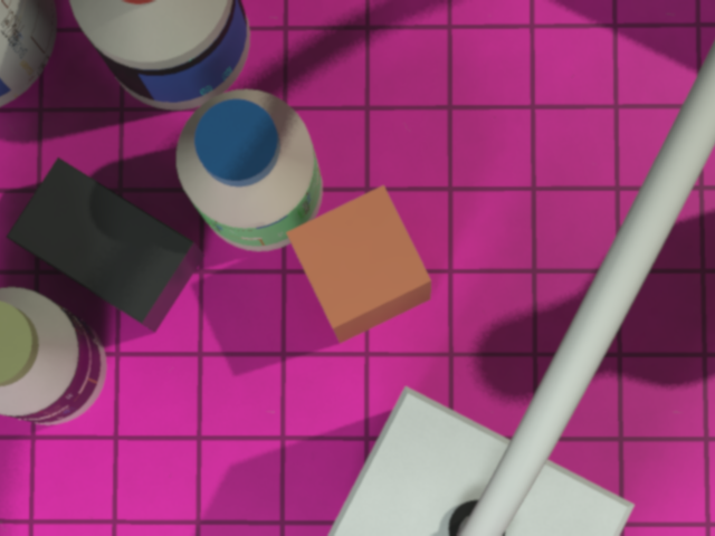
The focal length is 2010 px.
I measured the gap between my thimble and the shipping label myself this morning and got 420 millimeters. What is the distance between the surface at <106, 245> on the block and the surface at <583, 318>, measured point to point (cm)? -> 31.3 cm
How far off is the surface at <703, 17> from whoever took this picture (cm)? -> 83.2 cm
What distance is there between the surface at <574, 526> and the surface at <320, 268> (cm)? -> 14 cm
